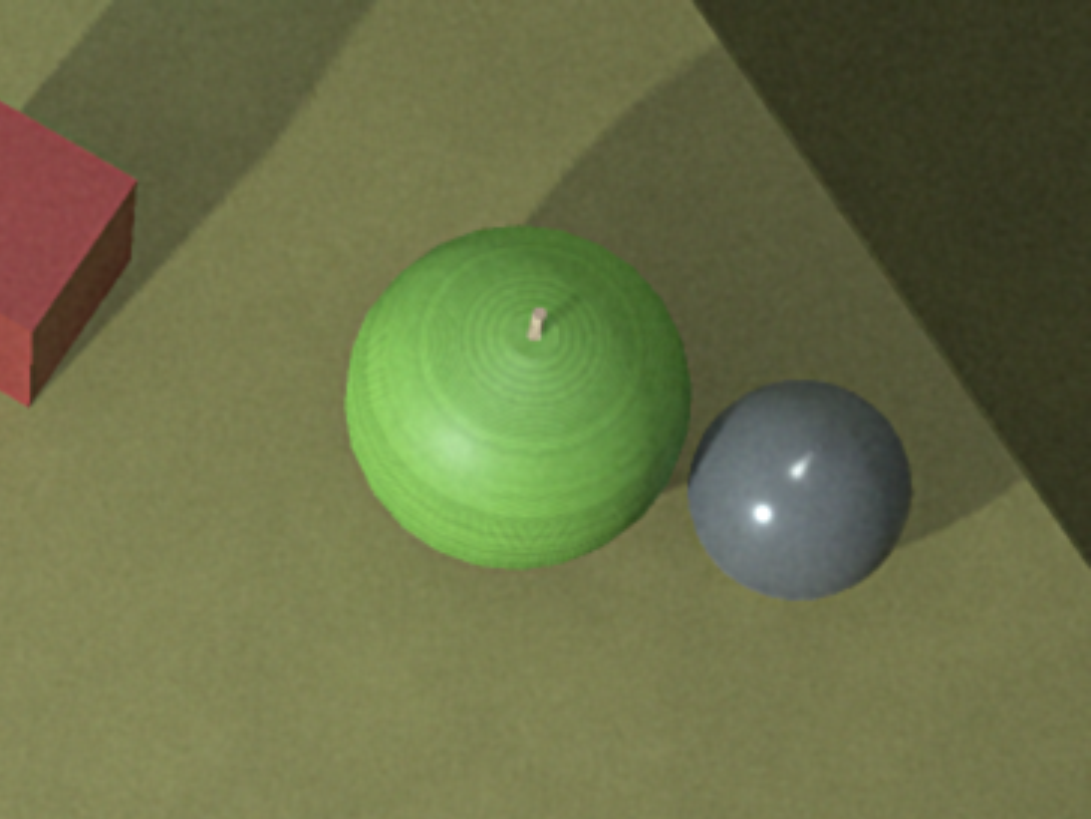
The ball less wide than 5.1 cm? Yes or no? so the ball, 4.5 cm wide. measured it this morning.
yes
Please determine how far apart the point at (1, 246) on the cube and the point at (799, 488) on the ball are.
Straight line: 17.2 cm.
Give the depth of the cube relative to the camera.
The camera is 112.8 cm from the cube.
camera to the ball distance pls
The depth is 110.3 cm.
